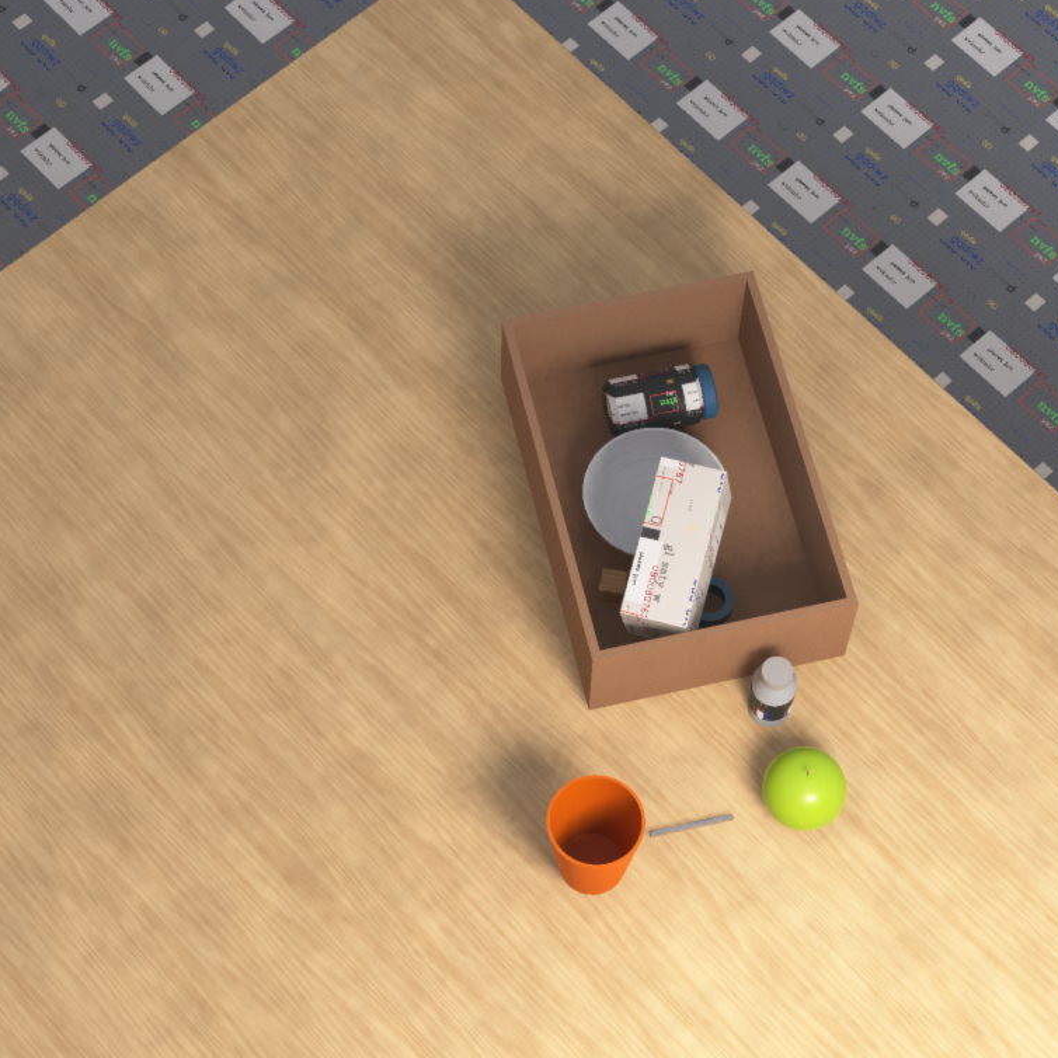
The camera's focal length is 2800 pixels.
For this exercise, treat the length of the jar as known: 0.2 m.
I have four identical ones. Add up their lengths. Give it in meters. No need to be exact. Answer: 0.8 m.
